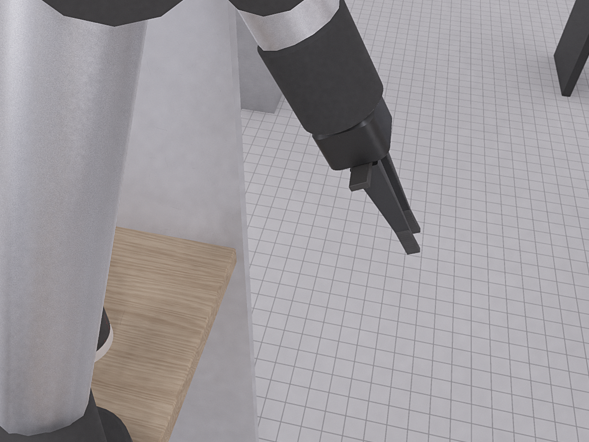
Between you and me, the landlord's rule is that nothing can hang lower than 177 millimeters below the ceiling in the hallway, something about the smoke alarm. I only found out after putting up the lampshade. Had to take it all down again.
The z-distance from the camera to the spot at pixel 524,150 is 2089 millimeters.
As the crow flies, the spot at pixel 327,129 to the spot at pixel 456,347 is 1251 millimeters.
